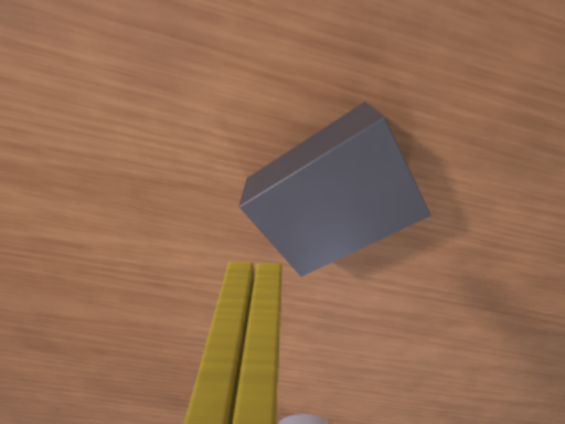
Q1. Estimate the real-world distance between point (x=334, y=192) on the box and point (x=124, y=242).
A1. Around 8.3 inches

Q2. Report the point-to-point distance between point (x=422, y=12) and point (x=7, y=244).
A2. Around 15.7 inches

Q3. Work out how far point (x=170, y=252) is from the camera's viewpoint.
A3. Around 10.7 inches

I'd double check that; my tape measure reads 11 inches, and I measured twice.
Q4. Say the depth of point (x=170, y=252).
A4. 11 inches

